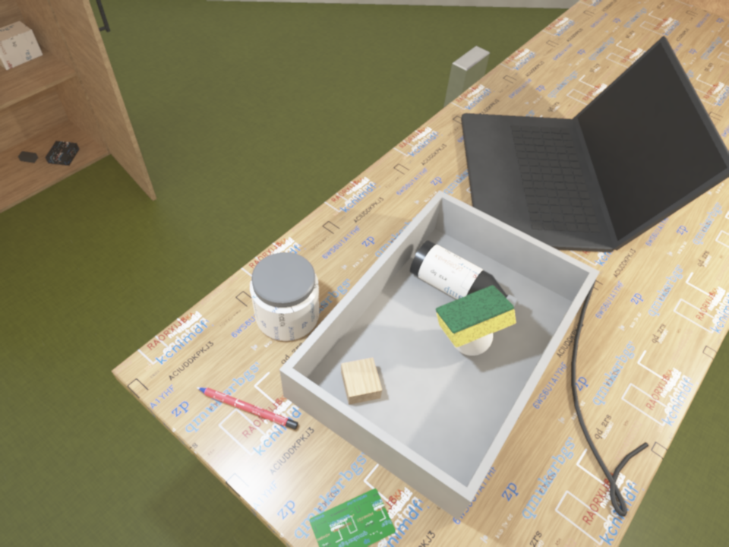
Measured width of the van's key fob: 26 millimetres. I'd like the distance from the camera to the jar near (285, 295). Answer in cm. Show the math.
Real size ≈ 8.6 cm
Edges: (251, 296), (318, 296)
Size in pixels = 318 − 251 = 67 px
Focal length ≈ 570 px
Depth = focal length × real size ÷ size in pixels = 570 × 8.6 ÷ 67 = 73.2 cm
